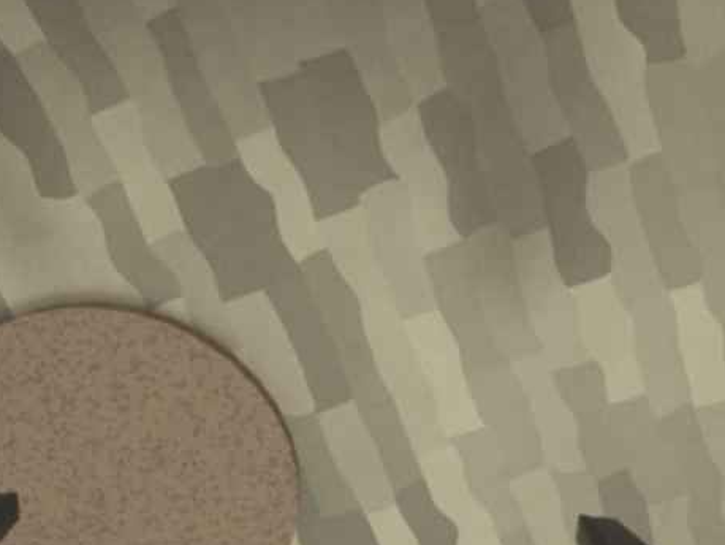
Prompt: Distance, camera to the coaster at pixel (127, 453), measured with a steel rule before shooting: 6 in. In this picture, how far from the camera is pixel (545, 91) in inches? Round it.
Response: 5 in

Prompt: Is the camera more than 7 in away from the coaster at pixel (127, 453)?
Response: no

